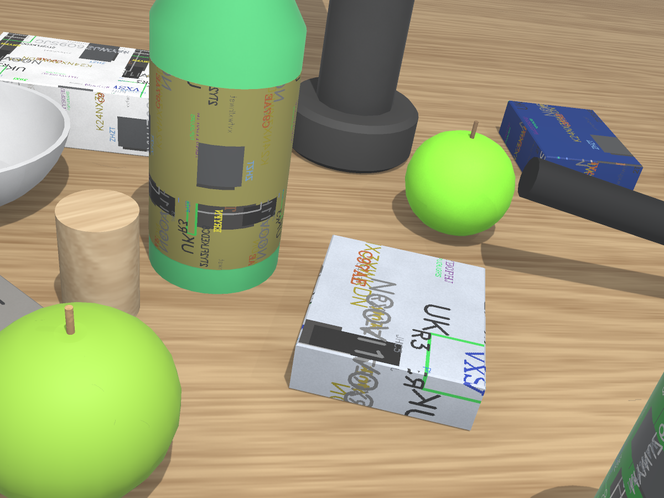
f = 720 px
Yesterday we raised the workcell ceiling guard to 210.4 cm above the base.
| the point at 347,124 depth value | 46.1 cm |
